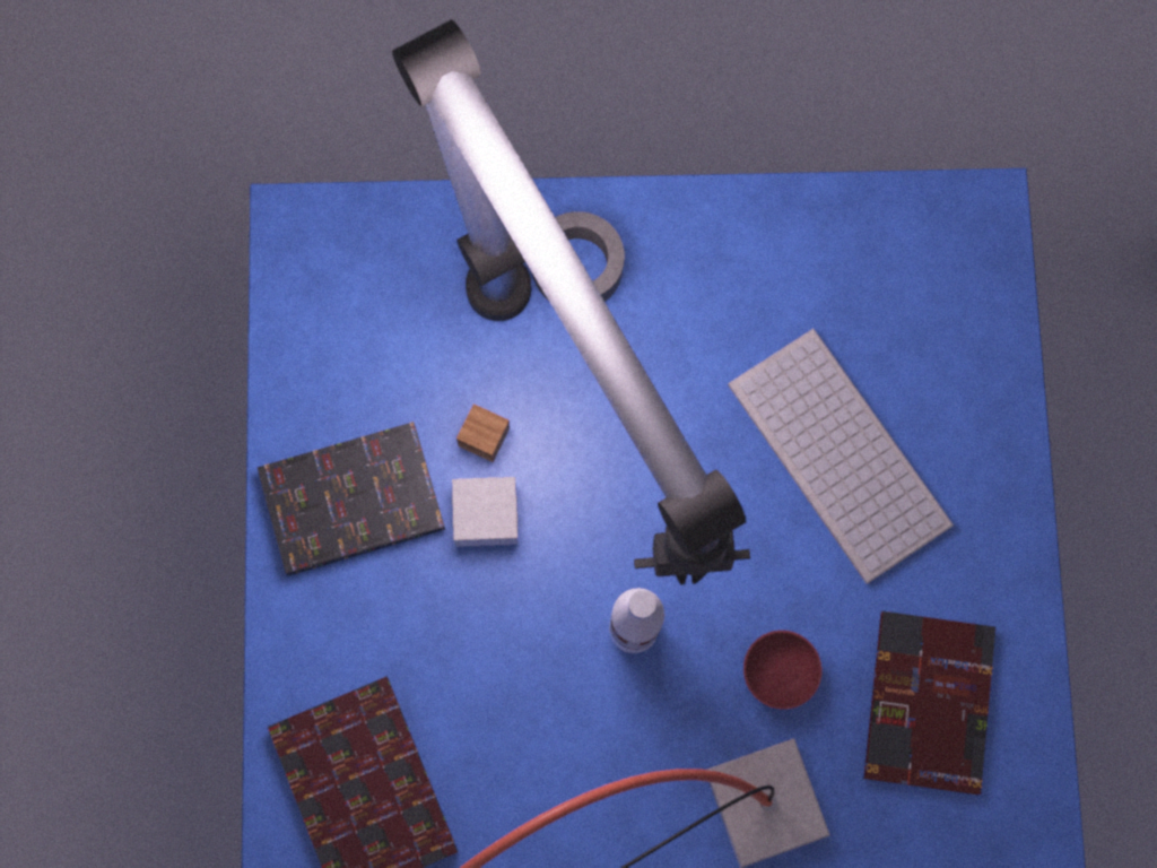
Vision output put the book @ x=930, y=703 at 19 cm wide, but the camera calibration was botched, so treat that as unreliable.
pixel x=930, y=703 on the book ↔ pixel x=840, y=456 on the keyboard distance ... 32 cm
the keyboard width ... 13 cm
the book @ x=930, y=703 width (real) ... 14 cm
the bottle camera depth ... 207 cm
